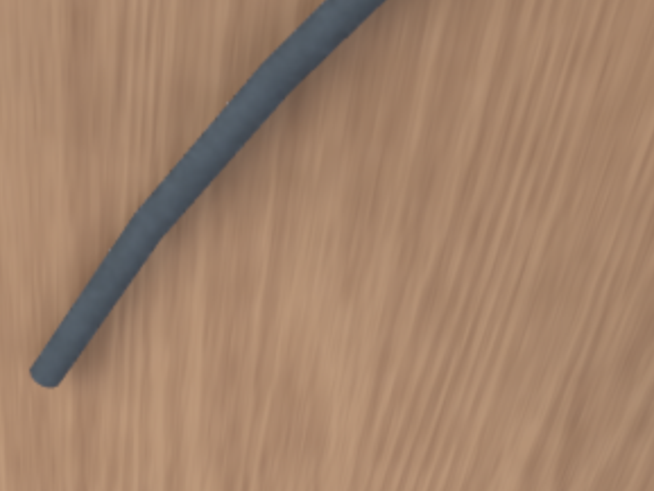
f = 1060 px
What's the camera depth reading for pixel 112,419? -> The camera depth at pixel 112,419 is 0.211 metres.
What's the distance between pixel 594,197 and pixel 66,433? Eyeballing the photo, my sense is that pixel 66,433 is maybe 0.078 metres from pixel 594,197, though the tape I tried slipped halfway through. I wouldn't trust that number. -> Taking depth into account, pixel 594,197 and pixel 66,433 are 0.113 metres apart.
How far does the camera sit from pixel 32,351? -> Along the camera's viewing axis, pixel 32,351 is 0.202 metres out.
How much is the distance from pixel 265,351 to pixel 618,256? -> Going straight from pixel 265,351 to pixel 618,256 covers 0.068 metres.
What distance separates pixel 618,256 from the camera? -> The z-distance from the camera to pixel 618,256 is 0.185 metres.
